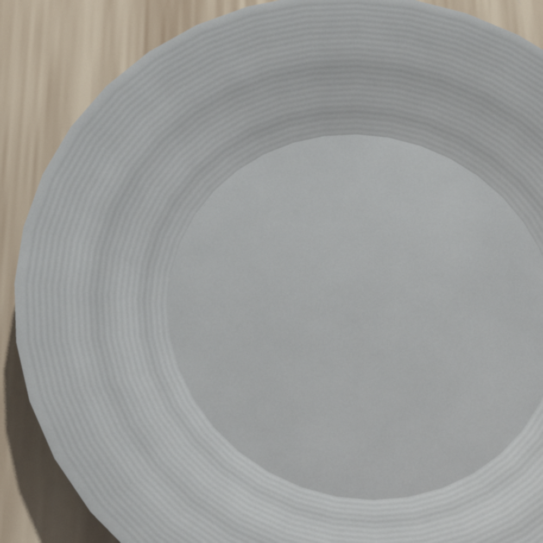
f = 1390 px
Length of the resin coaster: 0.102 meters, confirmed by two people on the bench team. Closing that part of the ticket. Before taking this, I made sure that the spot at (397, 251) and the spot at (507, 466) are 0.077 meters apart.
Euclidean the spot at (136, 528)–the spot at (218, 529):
0.024 meters.
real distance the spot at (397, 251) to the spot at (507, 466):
0.077 meters.
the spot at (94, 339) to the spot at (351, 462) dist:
0.085 meters.
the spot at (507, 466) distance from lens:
0.418 meters.
